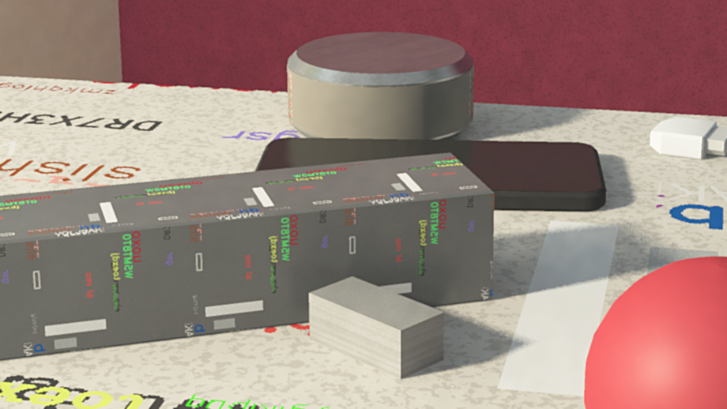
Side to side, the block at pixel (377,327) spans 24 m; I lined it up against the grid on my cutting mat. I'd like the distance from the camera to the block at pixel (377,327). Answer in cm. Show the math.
24 m can't be right, so I'll go by the picture.
Actual size ≈ 2.4 cm
Edge pixels: (362, 361), (389, 291)
Size in the image = √((389 - 362)² + (361 - 291)²) = 75 px
Focal length ≈ 1580 px
Depth = focal length × actual size / size in the image = 1580 × 2.4 / 75 = 50.6 cm
